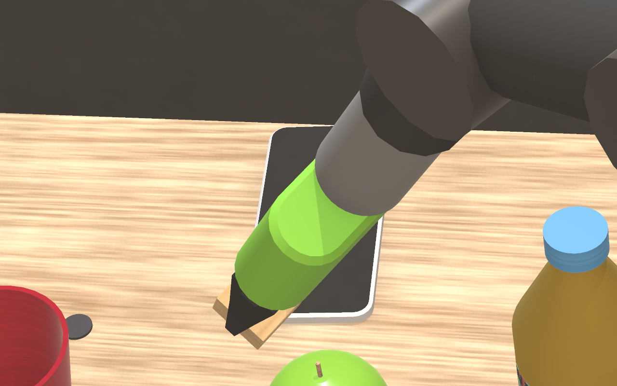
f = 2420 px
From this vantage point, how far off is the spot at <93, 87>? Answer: 185.5 centimeters or so.
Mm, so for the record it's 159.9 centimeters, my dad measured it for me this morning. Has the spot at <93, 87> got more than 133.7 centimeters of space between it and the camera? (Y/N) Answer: Y
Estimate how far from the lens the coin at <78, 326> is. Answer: Depth: 120.7 centimeters.
